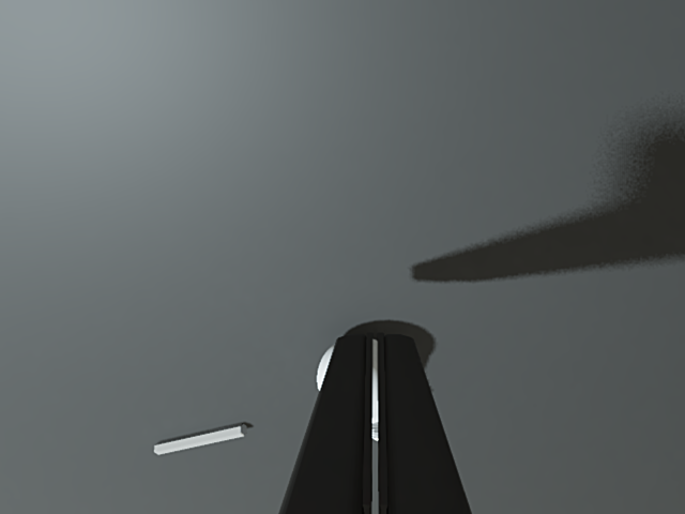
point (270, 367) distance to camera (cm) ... 15.2
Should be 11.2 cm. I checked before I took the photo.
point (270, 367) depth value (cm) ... 11.2
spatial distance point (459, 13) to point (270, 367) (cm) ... 9
